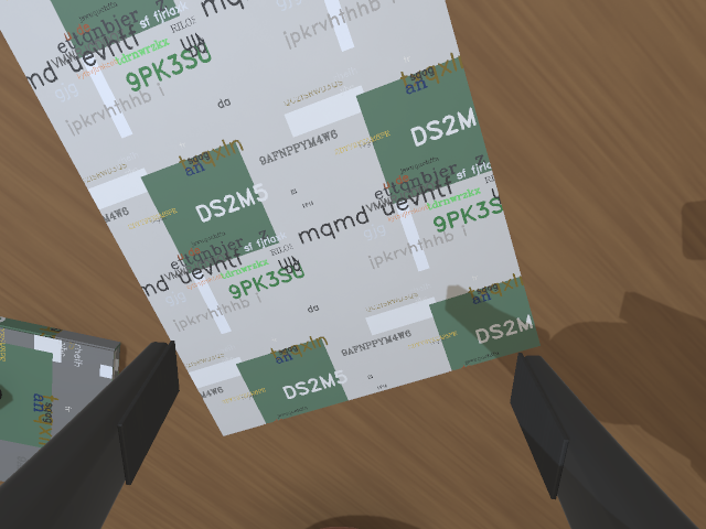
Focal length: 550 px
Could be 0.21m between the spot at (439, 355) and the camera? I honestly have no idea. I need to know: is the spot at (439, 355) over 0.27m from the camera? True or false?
True.
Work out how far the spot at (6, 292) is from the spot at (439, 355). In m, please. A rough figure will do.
0.26
